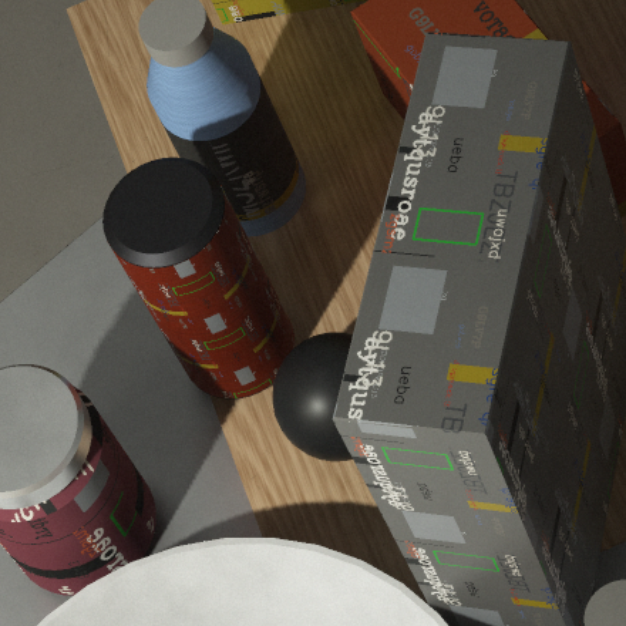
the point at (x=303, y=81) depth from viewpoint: 1351 mm
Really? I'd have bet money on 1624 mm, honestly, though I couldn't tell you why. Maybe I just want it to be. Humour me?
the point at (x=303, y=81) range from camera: 1351 mm
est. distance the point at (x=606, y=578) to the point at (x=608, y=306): 118 mm
